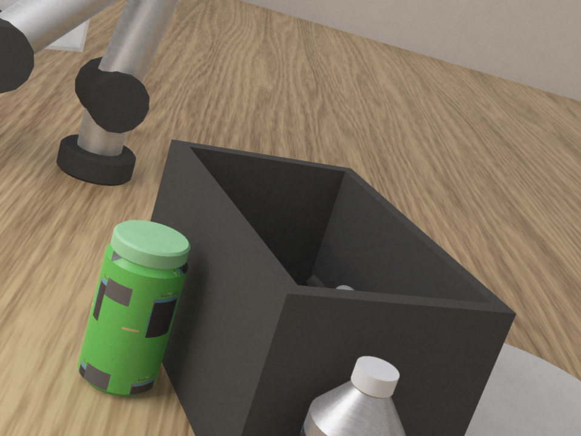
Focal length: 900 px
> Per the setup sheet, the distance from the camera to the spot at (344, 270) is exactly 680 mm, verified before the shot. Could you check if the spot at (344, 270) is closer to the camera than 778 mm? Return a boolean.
True
